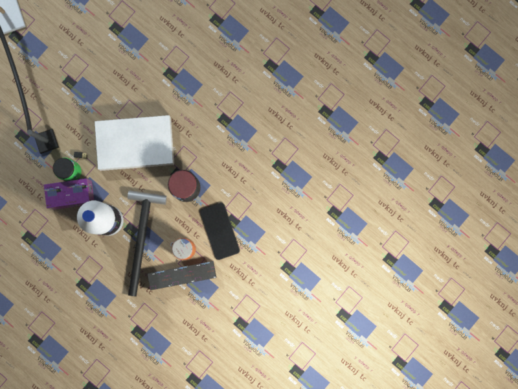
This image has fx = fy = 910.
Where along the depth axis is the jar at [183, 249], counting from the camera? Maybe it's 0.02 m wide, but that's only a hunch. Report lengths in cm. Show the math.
Real size: about 6.4 cm
Opposite edges: (171, 248), (195, 248)
Apparent size = 195 - 171 = 24 px
Depth = focal length * real size / apparent size = 910 * 6.4 / 24 = 242.7 cm
